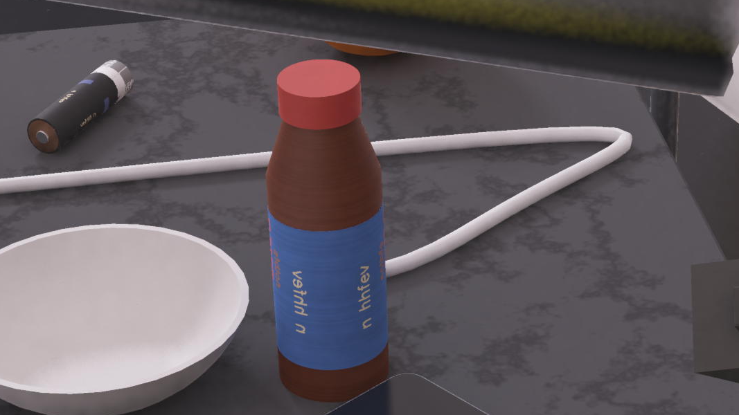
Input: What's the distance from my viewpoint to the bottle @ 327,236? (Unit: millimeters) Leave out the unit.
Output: 795
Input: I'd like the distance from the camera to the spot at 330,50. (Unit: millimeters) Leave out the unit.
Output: 1094
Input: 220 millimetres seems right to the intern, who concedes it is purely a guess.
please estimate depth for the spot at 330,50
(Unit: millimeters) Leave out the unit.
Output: 1094
